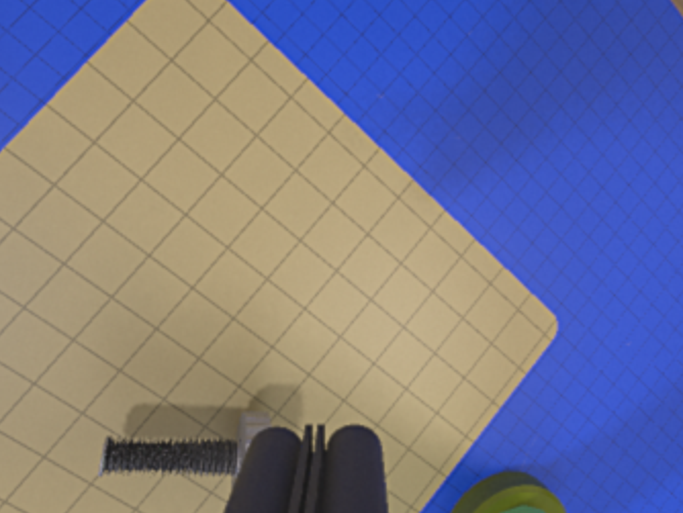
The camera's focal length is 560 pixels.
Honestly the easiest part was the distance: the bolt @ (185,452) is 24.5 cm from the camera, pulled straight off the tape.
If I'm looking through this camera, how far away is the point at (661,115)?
The depth is 29.9 cm.
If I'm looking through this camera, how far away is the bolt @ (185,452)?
It's 24.5 cm.
